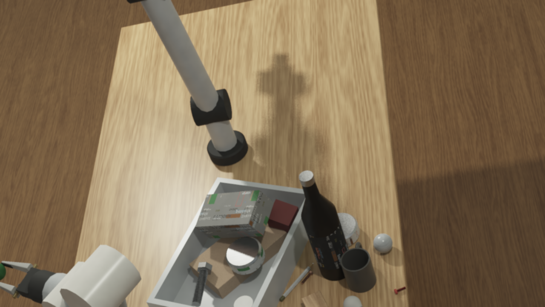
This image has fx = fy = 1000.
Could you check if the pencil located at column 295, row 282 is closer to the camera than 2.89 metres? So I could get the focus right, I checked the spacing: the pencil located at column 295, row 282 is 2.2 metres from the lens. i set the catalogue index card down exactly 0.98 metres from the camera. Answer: Yes.
